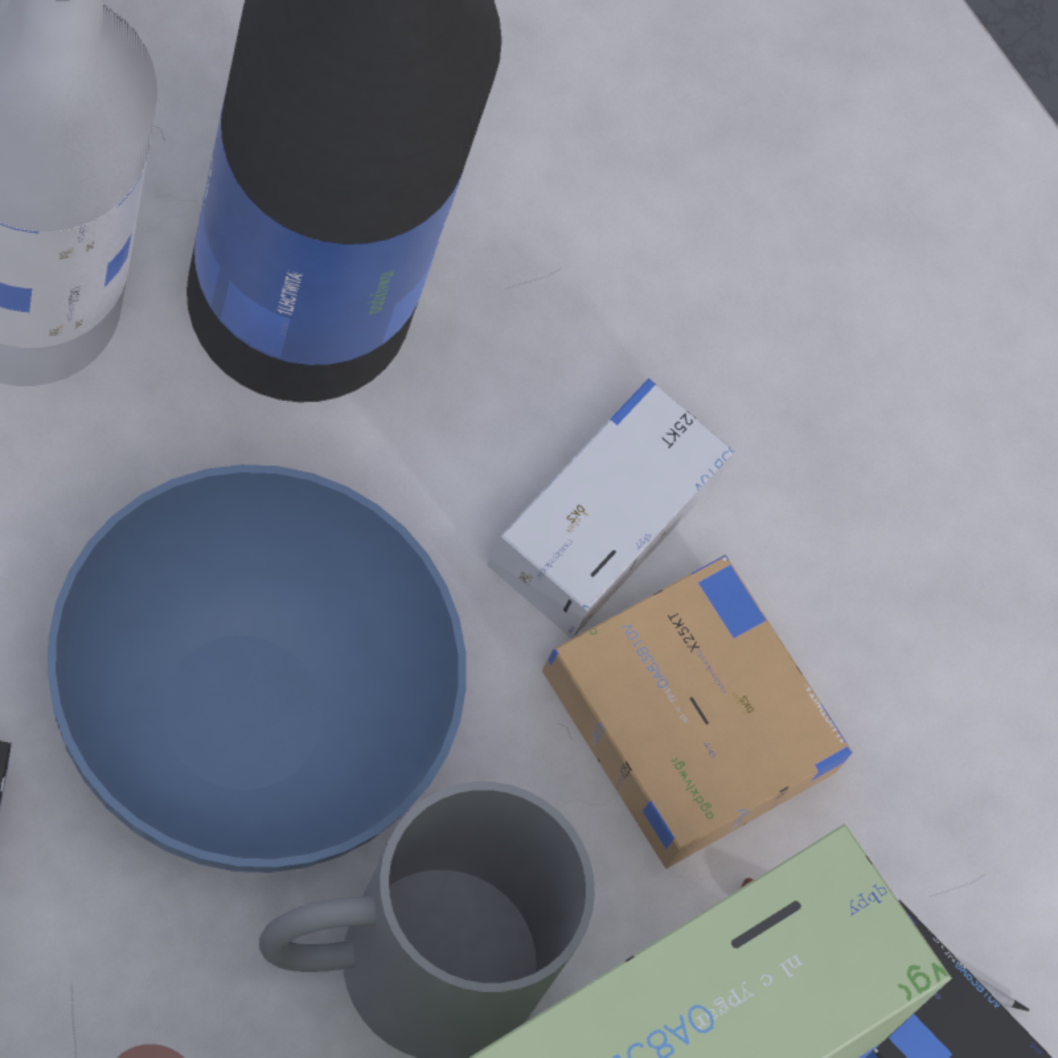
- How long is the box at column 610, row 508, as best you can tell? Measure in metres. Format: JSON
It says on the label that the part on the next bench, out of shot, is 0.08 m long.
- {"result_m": 0.09}
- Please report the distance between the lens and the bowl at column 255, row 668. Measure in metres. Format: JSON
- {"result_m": 1.59}
